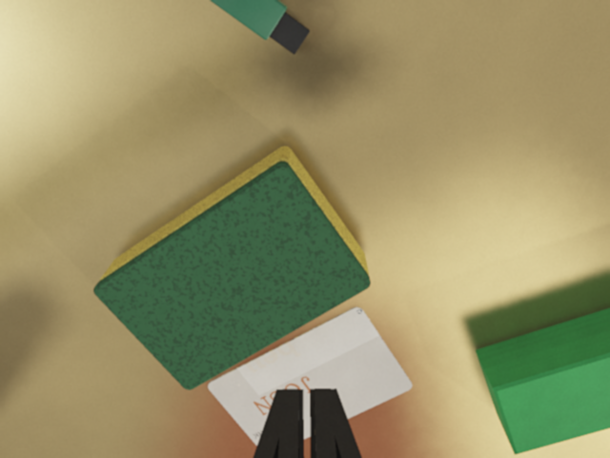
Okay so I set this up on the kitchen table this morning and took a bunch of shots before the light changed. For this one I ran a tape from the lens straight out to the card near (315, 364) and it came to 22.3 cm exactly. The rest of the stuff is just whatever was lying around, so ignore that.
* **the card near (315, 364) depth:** 22.3 cm
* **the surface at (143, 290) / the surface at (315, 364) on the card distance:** 7.7 cm
